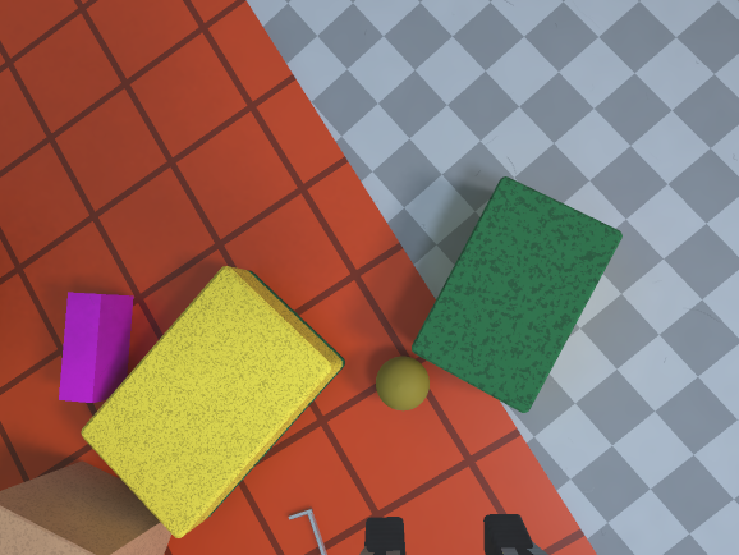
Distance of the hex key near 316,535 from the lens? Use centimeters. 31.3 cm.
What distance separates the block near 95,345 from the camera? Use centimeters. 31.3 cm.
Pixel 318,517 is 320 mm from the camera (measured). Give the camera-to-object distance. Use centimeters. 32 cm.
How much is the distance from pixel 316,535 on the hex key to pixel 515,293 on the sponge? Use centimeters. 16.3 cm.
